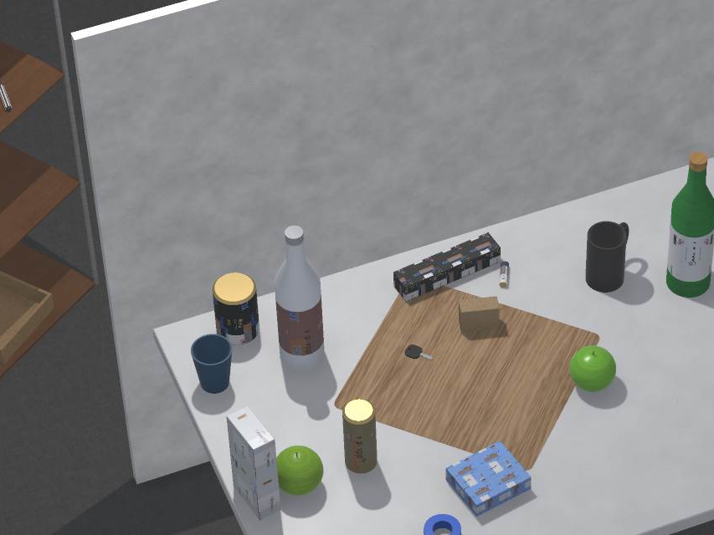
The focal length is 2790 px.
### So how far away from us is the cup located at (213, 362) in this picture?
4.69 m

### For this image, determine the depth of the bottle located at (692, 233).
4.68 m

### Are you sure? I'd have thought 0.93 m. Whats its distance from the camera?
4.68 m

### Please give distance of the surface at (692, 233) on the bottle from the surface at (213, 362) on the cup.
0.83 m

